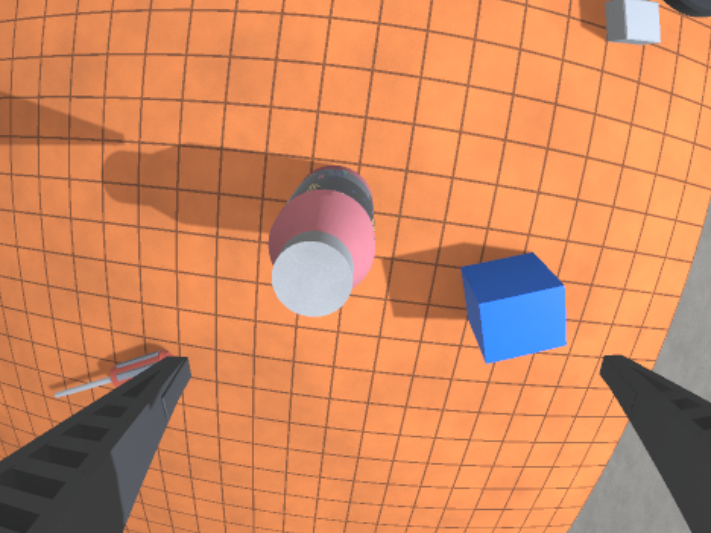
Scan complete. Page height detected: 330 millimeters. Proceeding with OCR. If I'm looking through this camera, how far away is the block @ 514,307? Roughly 248 millimeters.
